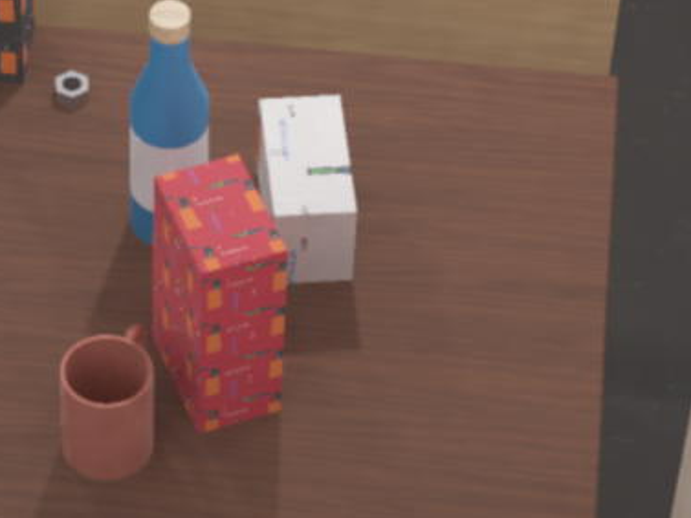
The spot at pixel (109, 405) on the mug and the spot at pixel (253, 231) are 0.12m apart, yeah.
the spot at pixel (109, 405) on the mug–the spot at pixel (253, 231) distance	0.12m
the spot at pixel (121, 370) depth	1.88m
